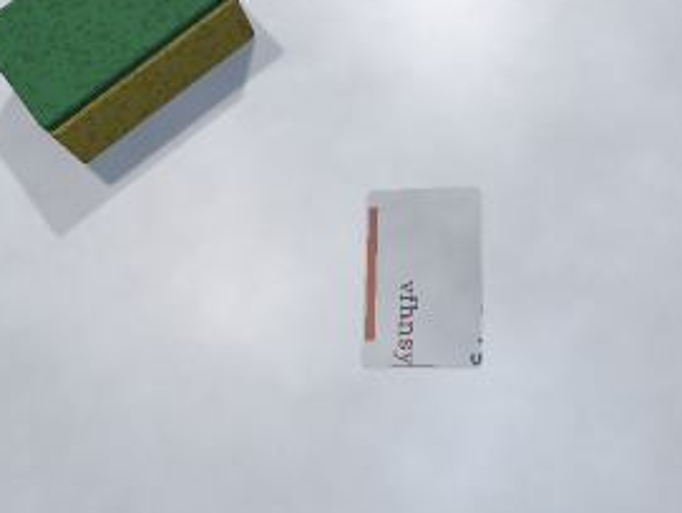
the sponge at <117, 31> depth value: 38 centimeters.
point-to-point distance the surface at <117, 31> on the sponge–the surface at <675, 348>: 29.4 centimeters.
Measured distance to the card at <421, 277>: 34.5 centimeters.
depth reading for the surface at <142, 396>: 35.4 centimeters.
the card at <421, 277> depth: 34.5 centimeters.
